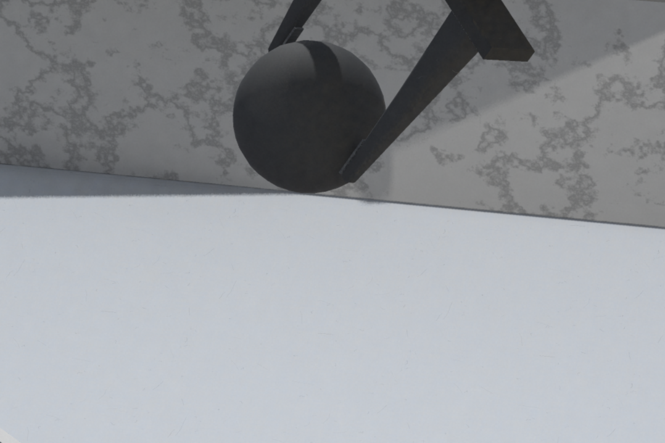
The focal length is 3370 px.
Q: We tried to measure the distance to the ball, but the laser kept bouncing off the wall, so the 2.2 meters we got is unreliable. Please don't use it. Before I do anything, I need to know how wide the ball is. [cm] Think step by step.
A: Distance ≈ 123.4 cm
Edges: (241, 82), (359, 142)
Size in pixels = √((359 − 241)² + (142 − 82)²) = 132 px
Real size = distance × size in pixels ÷ focal length = 123.4 × 132 ÷ 3370 = 4.8 cm
